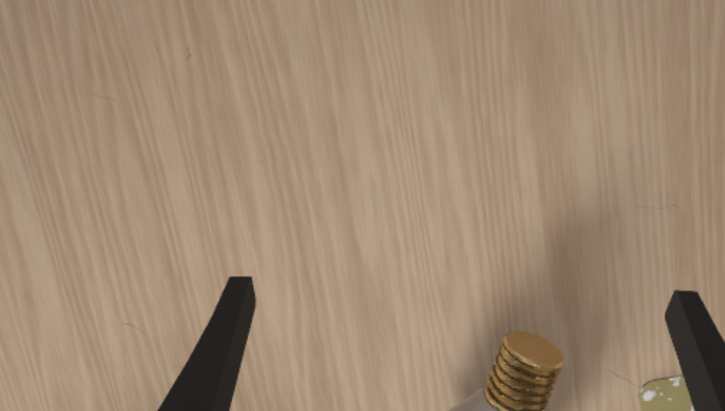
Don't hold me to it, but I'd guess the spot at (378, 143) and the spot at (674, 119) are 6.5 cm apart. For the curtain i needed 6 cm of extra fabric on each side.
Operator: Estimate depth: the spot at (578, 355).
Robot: 29.3 cm
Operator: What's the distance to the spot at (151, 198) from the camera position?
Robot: 31.3 cm
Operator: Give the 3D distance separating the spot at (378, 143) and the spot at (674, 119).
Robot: 11.8 cm
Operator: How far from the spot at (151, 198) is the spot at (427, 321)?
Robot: 13.6 cm
